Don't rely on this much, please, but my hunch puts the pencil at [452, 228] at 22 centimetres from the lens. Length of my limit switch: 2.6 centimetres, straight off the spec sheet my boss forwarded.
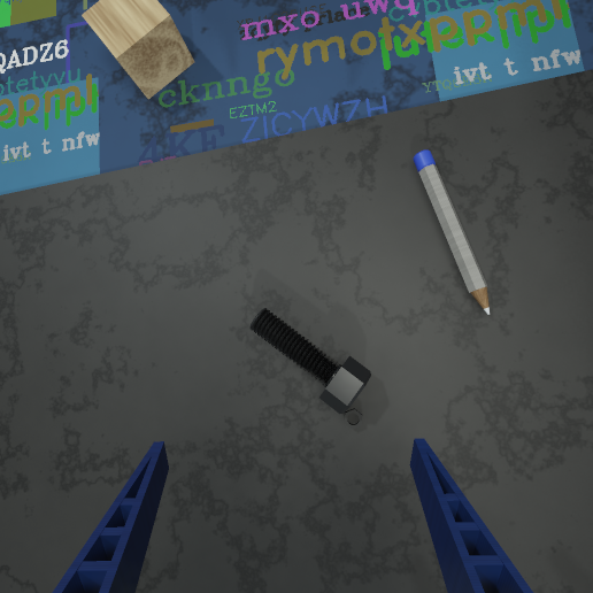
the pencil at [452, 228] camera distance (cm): 24
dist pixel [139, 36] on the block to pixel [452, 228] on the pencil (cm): 22
